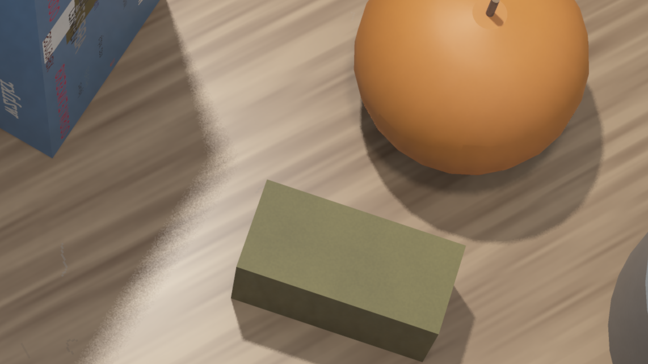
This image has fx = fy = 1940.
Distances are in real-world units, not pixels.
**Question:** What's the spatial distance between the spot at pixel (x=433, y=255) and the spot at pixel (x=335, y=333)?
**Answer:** Roughly 46 millimetres

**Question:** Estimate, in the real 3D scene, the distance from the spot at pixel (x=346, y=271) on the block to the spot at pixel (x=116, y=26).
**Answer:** Roughly 106 millimetres

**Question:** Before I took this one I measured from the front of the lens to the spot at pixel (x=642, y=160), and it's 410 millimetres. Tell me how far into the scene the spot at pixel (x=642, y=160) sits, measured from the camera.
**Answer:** 410 millimetres

